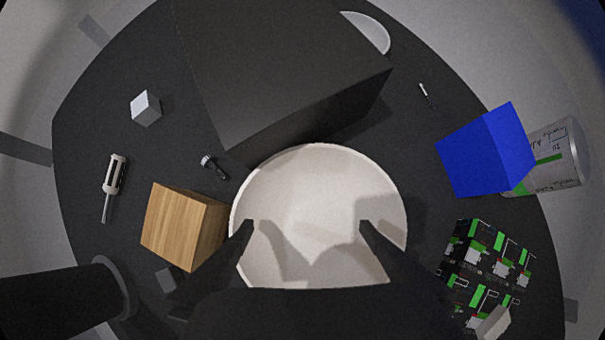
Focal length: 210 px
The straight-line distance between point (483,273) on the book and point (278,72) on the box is 24.6 centimeters.
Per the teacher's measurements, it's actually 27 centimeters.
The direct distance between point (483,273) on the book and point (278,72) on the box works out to 27 centimeters.
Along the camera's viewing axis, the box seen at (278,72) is 13.1 centimeters out.
